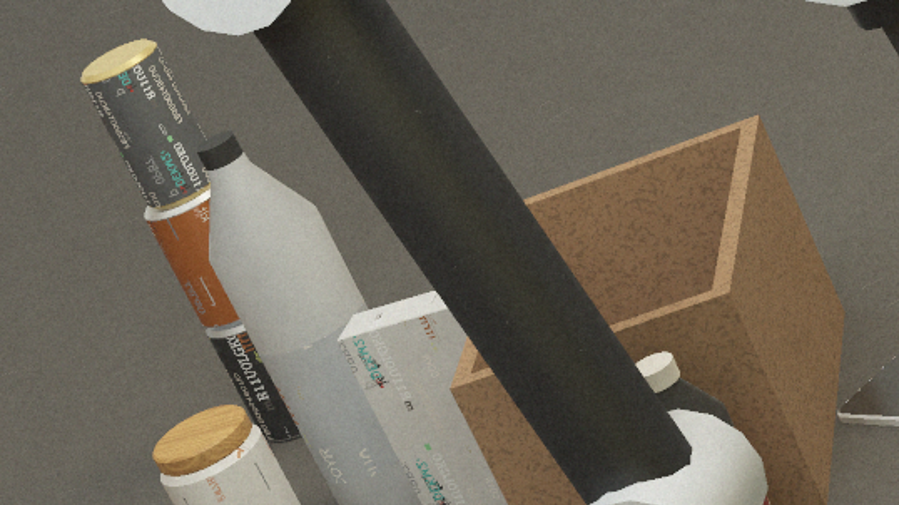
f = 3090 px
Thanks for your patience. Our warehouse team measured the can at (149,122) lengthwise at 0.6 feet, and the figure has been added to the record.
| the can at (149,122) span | 0.6 feet. |
